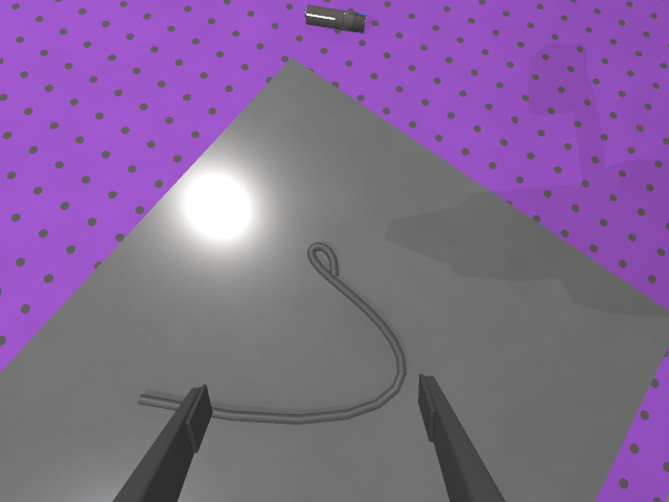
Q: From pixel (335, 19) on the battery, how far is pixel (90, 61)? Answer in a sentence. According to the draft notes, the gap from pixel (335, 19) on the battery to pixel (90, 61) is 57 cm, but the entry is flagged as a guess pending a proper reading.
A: The distance from pixel (335, 19) on the battery to pixel (90, 61) is 20.2 cm.
